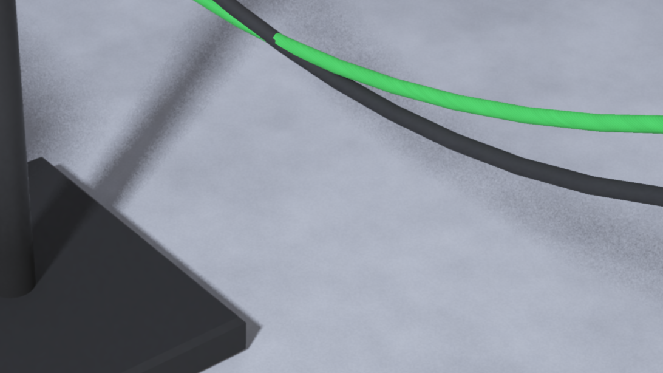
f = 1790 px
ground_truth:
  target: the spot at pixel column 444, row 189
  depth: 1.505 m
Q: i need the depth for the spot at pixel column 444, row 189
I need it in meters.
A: 1.505 m
